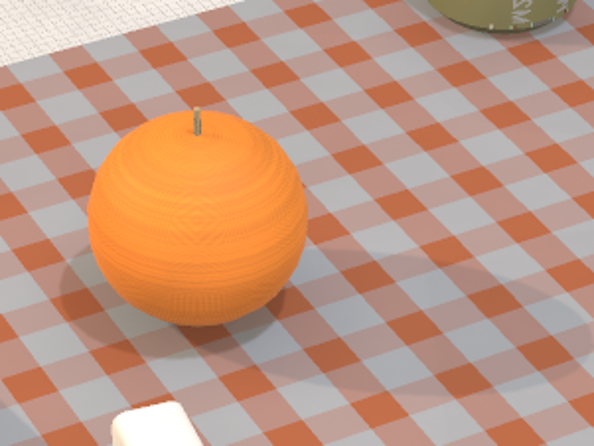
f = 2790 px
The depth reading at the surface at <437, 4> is 113.8 centimetres.
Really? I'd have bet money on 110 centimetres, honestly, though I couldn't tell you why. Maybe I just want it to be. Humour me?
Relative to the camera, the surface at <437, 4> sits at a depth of 113.8 centimetres.
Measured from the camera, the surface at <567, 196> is 104.6 centimetres away.
